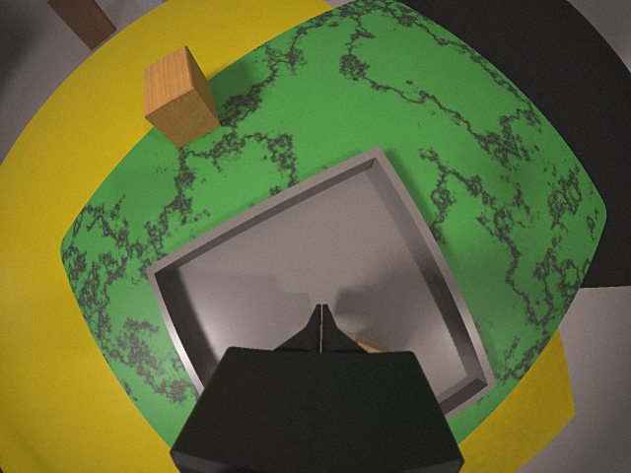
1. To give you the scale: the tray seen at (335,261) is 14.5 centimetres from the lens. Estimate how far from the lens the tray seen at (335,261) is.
Using the given value, 14.5 centimetres.
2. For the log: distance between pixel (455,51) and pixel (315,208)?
19.9 centimetres
